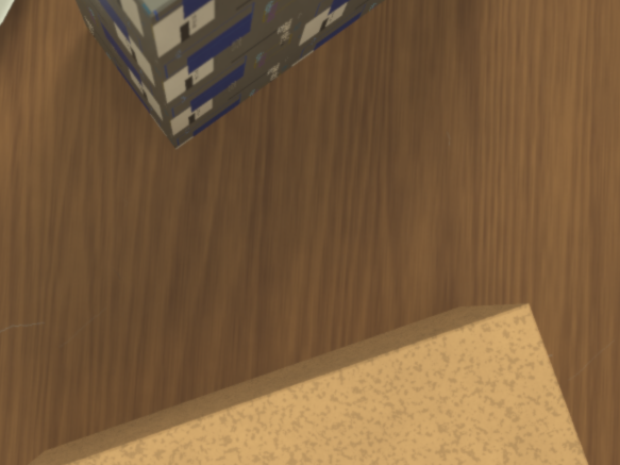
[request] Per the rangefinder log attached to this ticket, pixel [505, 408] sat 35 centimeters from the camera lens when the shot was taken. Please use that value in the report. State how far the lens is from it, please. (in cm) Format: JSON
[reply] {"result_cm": 35}
